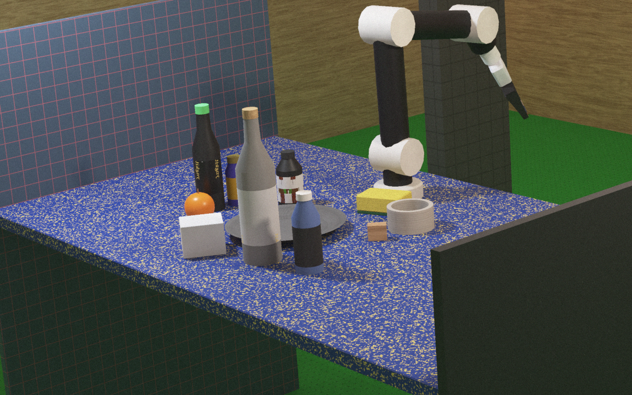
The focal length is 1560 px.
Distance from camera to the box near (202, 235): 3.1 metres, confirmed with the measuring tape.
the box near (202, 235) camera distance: 3.1 metres
